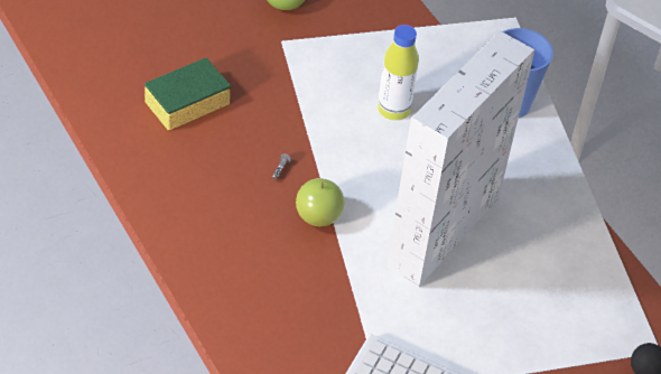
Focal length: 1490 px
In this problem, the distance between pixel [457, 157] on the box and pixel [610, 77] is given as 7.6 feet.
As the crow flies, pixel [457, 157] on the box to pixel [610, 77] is 7.6 feet.
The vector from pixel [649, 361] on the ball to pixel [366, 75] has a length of 2.8 feet.
